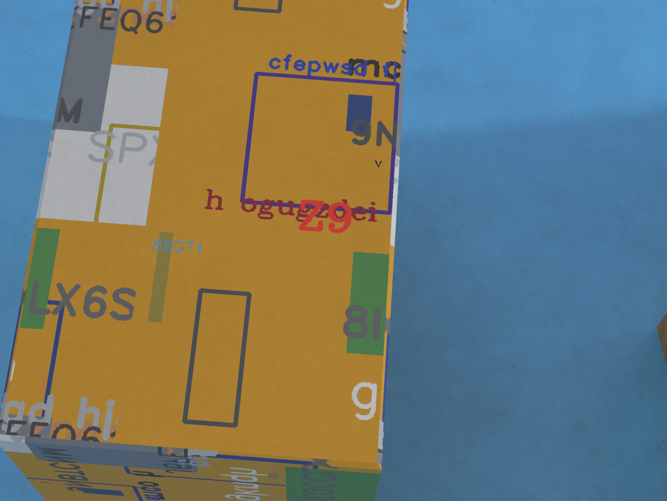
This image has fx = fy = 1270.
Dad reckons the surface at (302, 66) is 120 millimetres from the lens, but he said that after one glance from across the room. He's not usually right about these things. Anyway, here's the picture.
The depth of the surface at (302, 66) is 227 millimetres.
